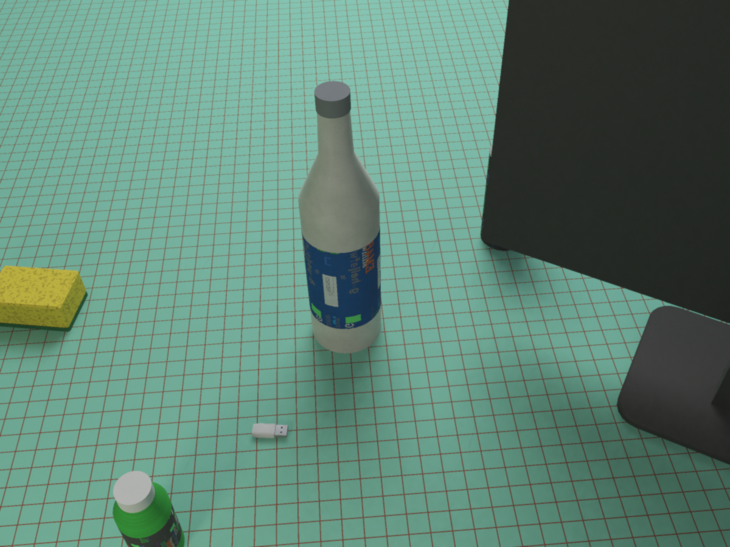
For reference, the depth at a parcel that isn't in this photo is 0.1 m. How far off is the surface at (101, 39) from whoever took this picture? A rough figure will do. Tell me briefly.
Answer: Relative to the camera, the surface at (101, 39) sits at a depth of 1.32 m.
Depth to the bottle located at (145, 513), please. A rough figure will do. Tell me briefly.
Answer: Relative to the camera, the bottle located at (145, 513) sits at a depth of 0.64 m.
